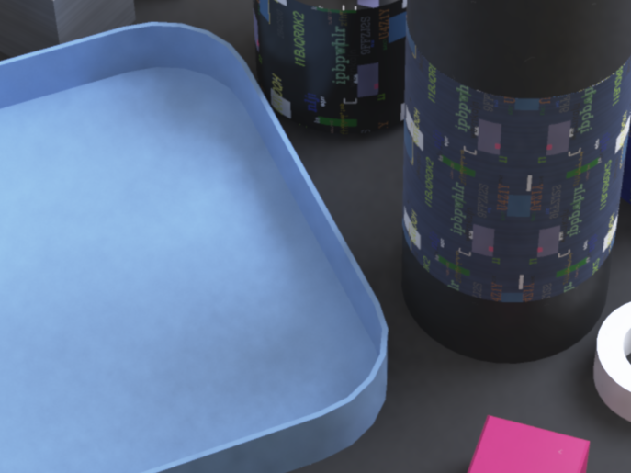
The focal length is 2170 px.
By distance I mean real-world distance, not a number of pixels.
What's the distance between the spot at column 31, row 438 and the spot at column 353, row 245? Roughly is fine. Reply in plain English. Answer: The vector from the spot at column 31, row 438 to the spot at column 353, row 245 has a length of 16 centimetres.
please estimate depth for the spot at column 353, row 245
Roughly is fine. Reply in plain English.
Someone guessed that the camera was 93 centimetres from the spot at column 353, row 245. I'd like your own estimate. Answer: The distance from the camera to the spot at column 353, row 245 is 94 centimetres.
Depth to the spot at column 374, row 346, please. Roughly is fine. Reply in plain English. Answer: The camera sees the spot at column 374, row 346 at a depth of 90 centimetres.
